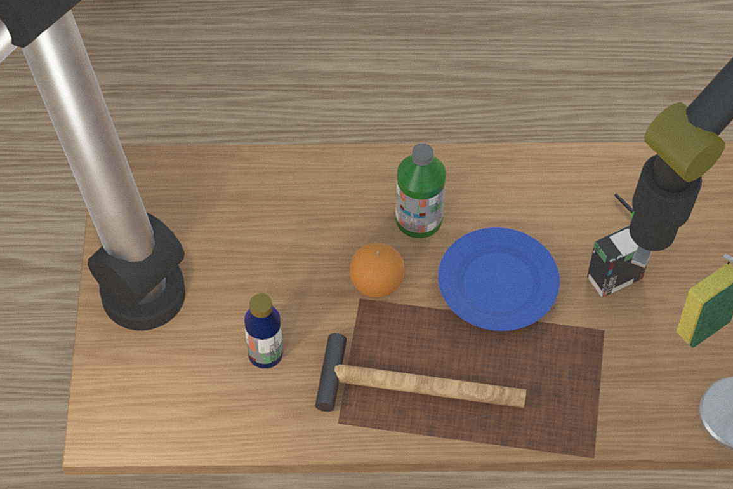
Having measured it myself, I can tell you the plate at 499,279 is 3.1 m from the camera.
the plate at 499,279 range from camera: 3.1 m
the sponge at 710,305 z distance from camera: 2.57 m
